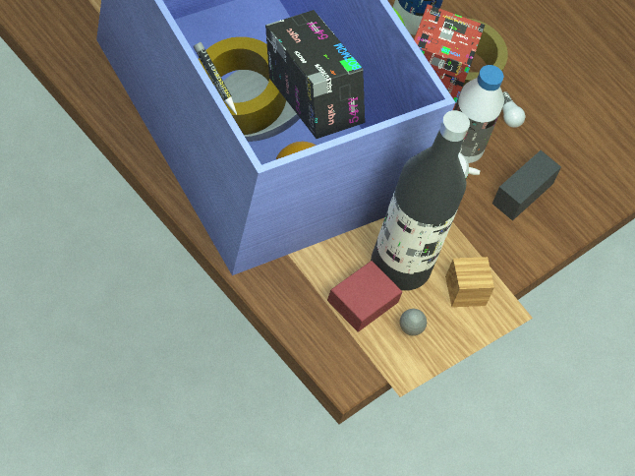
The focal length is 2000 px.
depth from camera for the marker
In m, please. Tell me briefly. 2.36 m from the camera.
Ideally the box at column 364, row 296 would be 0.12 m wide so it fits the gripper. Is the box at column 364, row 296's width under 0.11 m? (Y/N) Y
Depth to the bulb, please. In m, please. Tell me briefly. Roughly 2.57 m.
